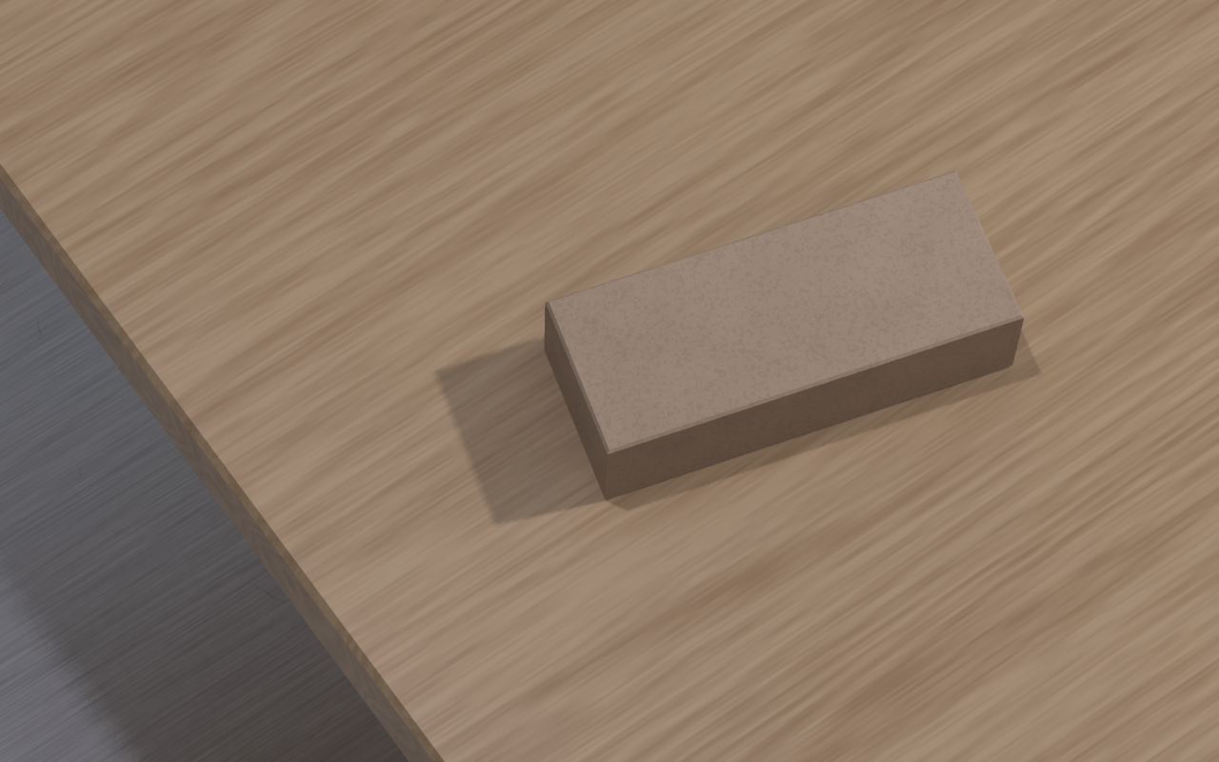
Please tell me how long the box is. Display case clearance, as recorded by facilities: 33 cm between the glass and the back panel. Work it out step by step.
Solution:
Depth ≈ 114.1 cm
Endpoints: (566, 403), (997, 261)
Size in pixels = √((997 - 566)² + (403 - 261)²) = 454 px
Focal length ≈ 4230 px
True size = depth × size in pixels / focal length = 114.1 × 454 / 4230 = 12.2 cm
